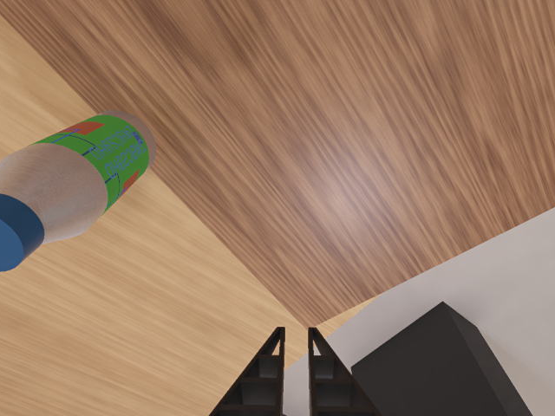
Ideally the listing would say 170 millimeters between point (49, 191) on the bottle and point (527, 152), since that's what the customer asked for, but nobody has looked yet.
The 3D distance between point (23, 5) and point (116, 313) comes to 253 millimeters.
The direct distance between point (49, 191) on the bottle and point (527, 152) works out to 300 millimeters.
